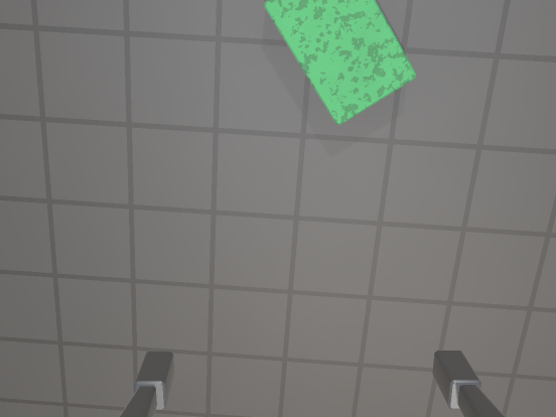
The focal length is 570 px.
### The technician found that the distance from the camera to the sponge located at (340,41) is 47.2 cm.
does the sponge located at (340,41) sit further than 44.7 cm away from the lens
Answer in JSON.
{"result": true}

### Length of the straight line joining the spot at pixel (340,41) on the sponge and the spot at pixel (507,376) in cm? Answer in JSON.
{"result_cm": 39.9}

